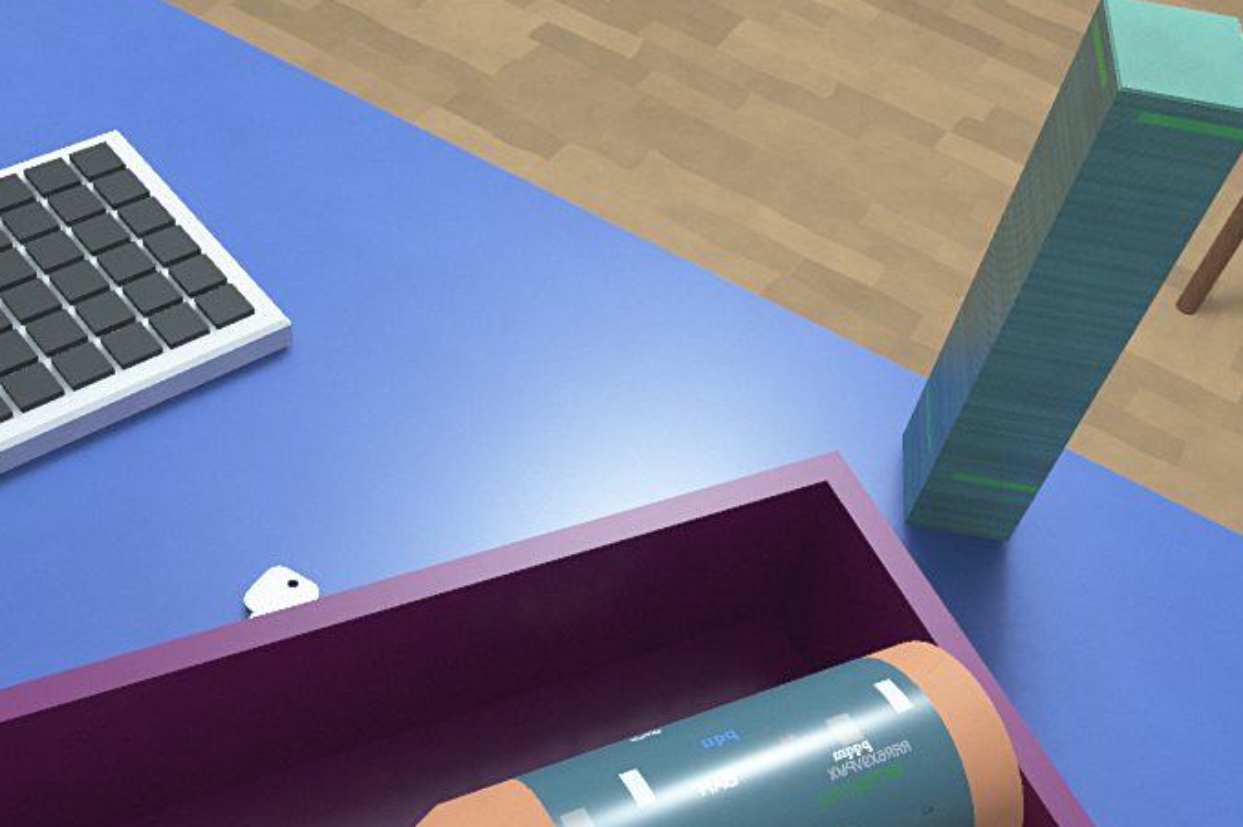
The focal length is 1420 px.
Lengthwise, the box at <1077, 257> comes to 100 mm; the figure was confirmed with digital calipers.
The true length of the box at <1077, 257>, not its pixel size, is 100 mm.
